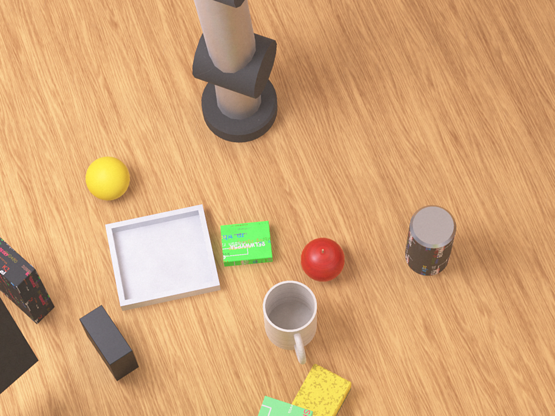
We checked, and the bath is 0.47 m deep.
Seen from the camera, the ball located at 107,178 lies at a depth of 2.14 m.
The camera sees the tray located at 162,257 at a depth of 2.16 m.
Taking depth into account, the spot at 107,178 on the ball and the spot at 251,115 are 0.24 m apart.
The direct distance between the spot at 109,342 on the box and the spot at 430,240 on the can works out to 0.47 m.
